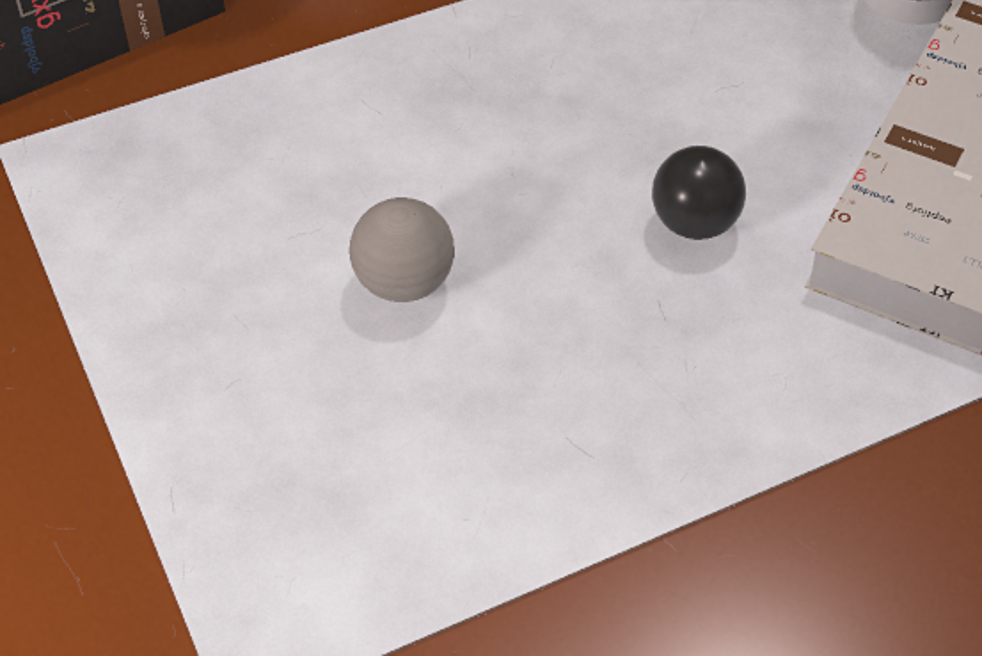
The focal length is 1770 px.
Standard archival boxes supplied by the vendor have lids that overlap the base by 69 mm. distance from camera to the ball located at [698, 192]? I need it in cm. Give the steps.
Real size ≈ 3.8 cm
Endpoints: (652, 192), (744, 192)
Size in the image = 744 − 652 = 92 px
Distance from the camera = focal length × real size / size in the image = 1770 × 3.8 / 92 = 73.1 cm
